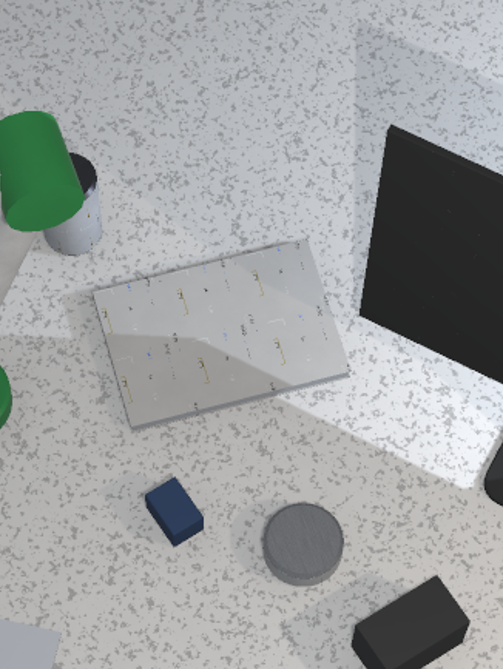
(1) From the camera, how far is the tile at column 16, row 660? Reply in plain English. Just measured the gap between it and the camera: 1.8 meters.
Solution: It's 1.8 meters.
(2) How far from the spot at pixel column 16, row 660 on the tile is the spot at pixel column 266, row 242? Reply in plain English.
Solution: It comes to 0.47 meters.
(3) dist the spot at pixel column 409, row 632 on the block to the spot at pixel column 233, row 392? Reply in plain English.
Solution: I get 0.29 meters.
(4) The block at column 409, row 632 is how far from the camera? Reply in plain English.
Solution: It's 1.76 meters away.
